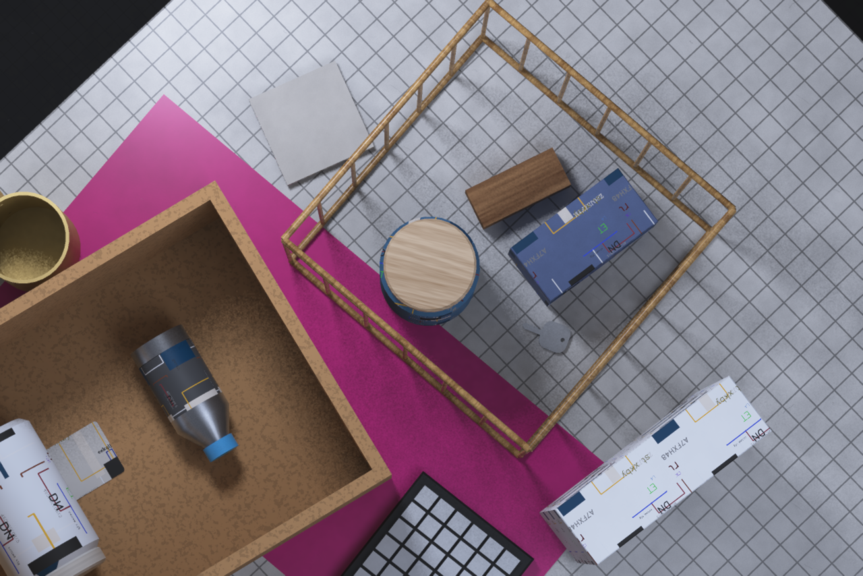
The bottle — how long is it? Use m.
0.12
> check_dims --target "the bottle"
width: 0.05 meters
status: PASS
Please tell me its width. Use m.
0.05
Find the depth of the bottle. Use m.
2.88
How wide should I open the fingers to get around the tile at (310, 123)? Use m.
0.08
